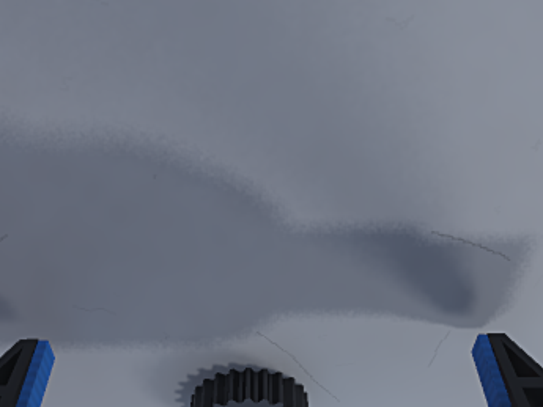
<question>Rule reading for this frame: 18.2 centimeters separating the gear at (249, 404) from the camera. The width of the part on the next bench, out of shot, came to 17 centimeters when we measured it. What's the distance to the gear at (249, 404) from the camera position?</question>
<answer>18.2 centimeters</answer>
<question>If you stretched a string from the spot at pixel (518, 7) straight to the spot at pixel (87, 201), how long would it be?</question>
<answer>10.3 centimeters</answer>
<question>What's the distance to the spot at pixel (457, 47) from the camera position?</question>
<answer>11.8 centimeters</answer>
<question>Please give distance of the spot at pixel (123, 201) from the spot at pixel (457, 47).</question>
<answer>8.2 centimeters</answer>
